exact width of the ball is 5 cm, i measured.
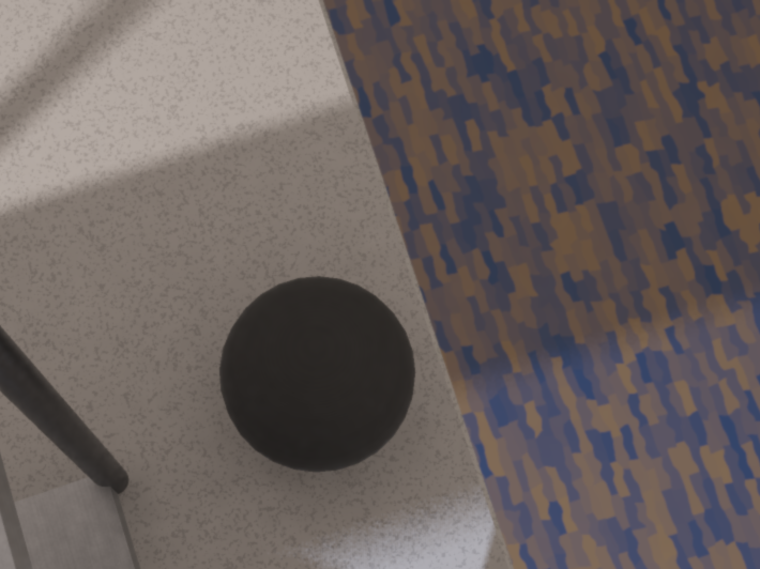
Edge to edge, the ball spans 5 cm.
